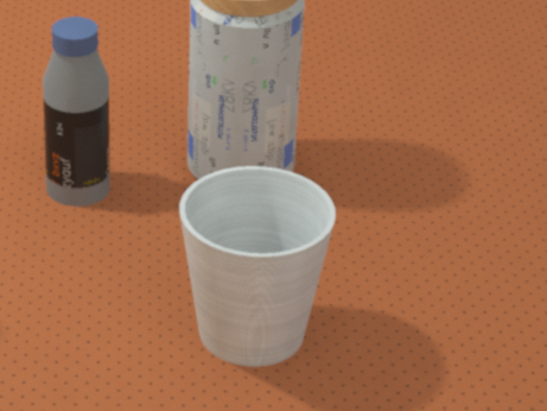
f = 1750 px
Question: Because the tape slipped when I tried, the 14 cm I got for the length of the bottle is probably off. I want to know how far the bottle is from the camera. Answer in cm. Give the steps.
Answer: True size ~ 13.1 cm
Opposite edges: (74, 17), (77, 206)
Size in pixels = sqrt((77 - 74)**2 + (206 - 17)**2) = 189 px
Depth = focal length * true size / size in pixels = 1750 * 13.1 / 189 = 121.3 cm
